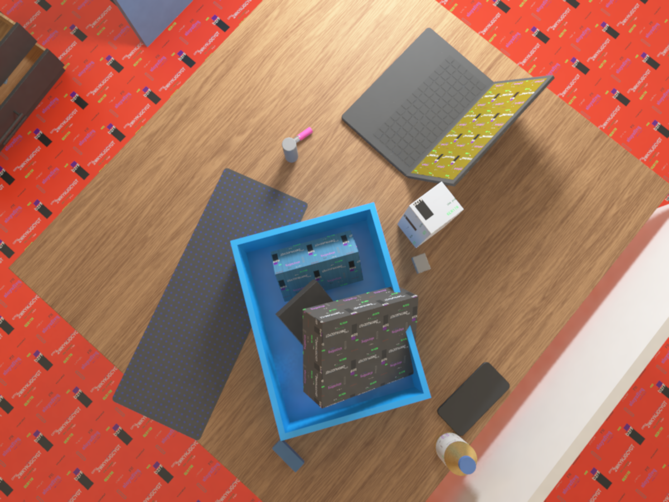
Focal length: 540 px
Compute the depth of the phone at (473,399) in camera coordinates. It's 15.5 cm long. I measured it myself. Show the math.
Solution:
True size = 15.5 cm (as stated)
Edges: (447, 424), (498, 373)
Size in the image = sqrt((498 - 447)**2 + (424 - 373)**2) = 72 px
Distance = focal length * true size / size in the image = 540 * 15.5 / 72 = 116.2 cm
